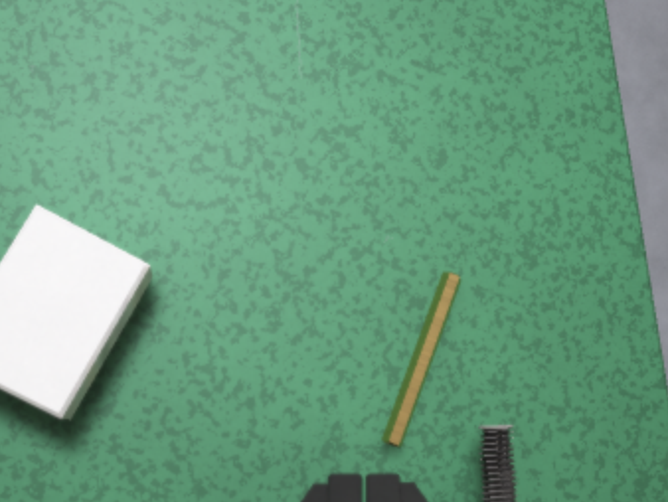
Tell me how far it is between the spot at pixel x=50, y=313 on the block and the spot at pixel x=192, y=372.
0.033 metres
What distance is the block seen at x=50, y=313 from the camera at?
0.16 metres
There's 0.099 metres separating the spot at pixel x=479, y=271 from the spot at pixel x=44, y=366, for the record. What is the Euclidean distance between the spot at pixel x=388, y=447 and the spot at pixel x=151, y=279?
0.065 metres
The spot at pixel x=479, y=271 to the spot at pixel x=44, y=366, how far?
0.099 metres
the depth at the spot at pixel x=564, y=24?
0.211 metres
